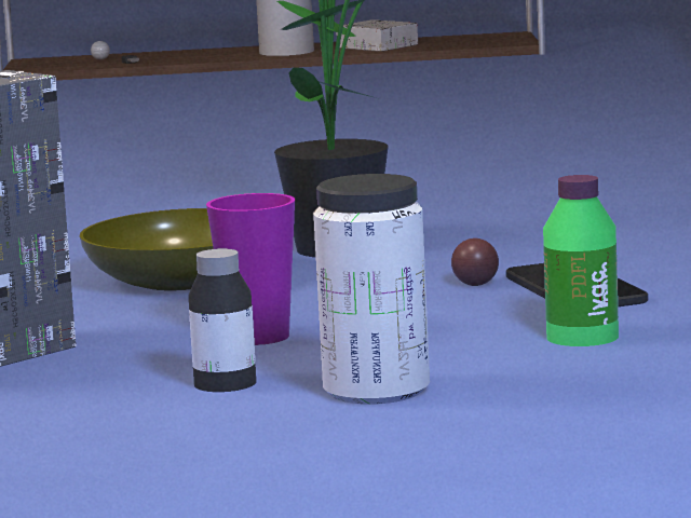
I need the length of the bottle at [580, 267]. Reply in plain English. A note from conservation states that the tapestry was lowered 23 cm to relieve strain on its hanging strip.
13 cm or so.
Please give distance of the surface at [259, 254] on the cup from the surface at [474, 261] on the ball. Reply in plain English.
Around 23 cm, point to point.
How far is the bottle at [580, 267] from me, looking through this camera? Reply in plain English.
180 cm from the camera.
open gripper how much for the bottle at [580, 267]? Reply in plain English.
5 cm wide.
